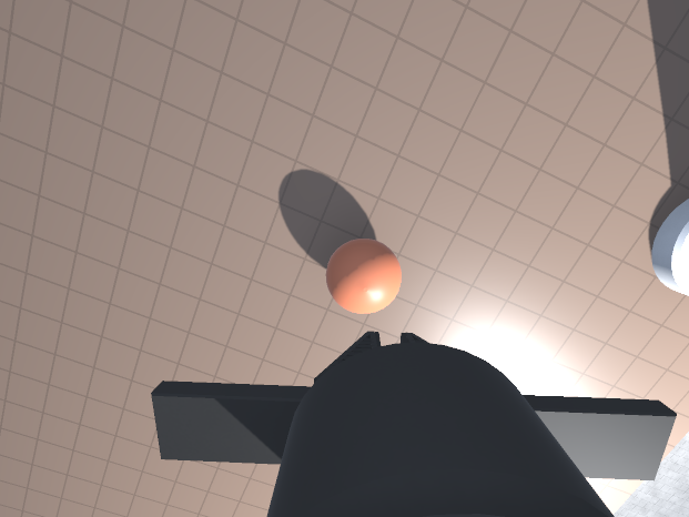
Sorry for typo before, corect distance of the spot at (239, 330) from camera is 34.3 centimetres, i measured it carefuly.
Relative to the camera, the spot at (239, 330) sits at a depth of 34.3 centimetres.
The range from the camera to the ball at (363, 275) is 25.5 centimetres.
